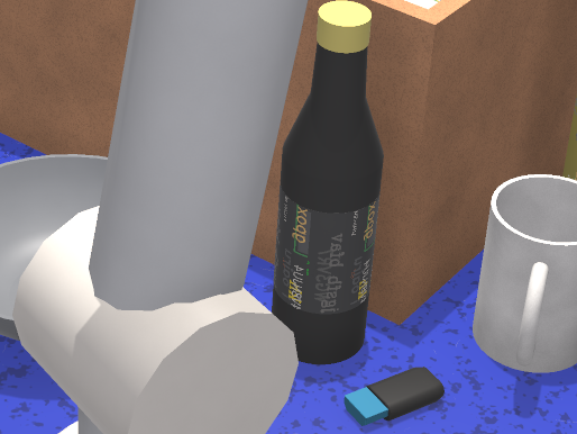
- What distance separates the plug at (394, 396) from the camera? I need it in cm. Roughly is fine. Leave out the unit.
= 104
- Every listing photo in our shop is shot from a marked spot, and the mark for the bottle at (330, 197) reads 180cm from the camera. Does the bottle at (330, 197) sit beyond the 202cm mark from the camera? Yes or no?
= no
